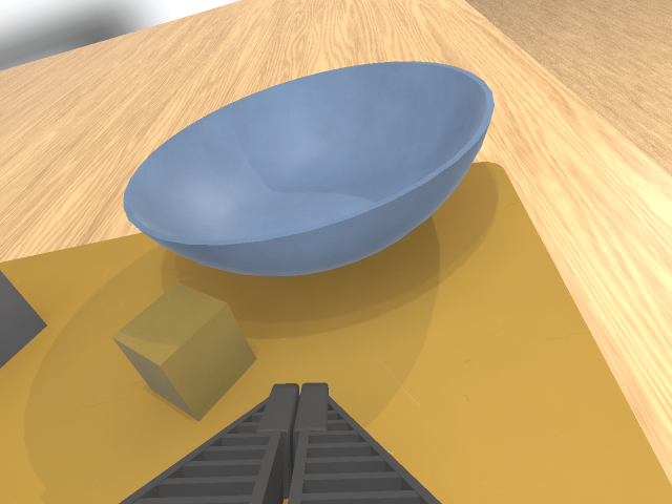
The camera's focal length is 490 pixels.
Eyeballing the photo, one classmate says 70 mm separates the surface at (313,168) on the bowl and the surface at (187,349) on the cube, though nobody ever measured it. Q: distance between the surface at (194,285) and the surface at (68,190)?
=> Around 238 mm, point to point.
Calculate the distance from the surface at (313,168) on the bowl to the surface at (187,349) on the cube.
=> ~168 mm
